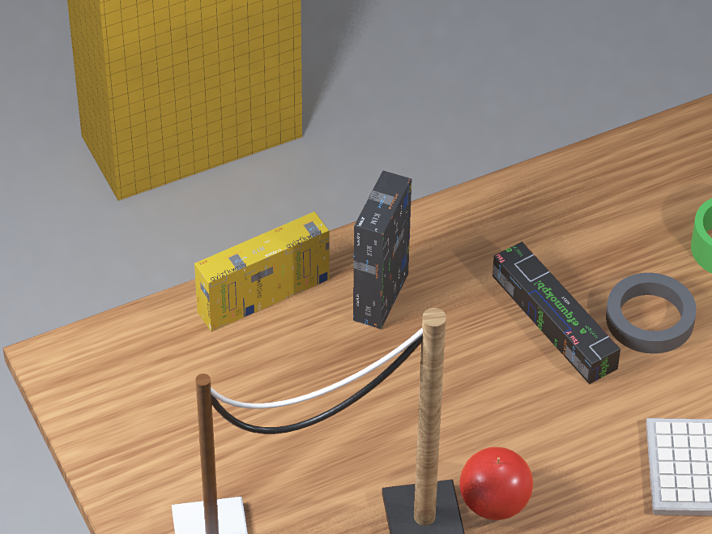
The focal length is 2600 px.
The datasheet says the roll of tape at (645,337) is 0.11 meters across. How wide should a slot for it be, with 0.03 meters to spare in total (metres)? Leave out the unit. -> 0.14
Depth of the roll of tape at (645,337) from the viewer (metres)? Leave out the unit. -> 3.24
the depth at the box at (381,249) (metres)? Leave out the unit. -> 3.16
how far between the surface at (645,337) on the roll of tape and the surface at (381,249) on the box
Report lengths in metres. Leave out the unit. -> 0.36
